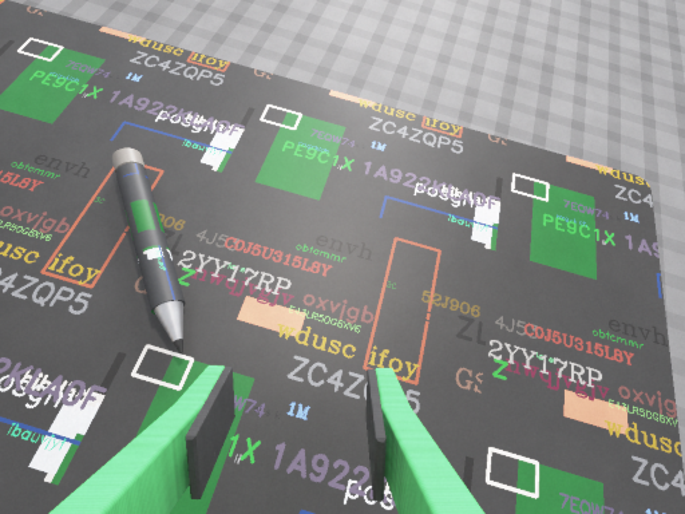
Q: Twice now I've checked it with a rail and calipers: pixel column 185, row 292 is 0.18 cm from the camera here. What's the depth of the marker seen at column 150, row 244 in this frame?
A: About 19.5 cm
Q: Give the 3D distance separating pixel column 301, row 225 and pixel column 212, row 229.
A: About 4.8 cm
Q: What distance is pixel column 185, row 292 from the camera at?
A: 0.18 cm can't be right. It looks like about 20.2 cm.
